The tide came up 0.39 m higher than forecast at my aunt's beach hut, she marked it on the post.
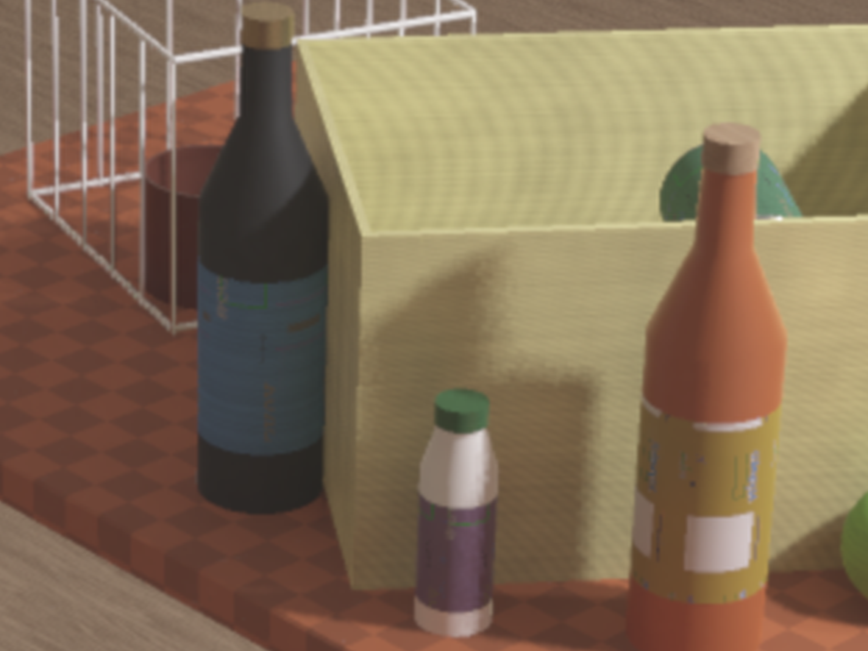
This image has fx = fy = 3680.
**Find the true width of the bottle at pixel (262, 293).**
about 0.07 m

